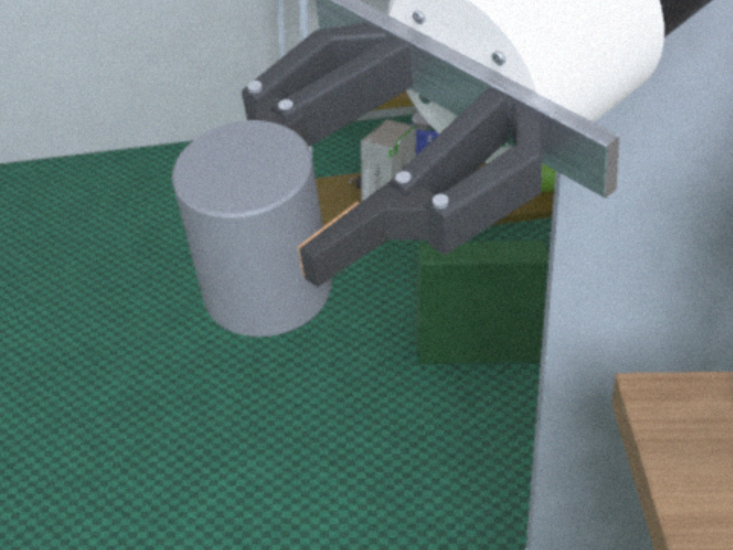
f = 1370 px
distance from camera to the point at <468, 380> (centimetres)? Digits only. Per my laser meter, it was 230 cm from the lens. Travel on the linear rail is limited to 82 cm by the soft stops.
230
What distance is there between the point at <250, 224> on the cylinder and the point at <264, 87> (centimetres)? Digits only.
8
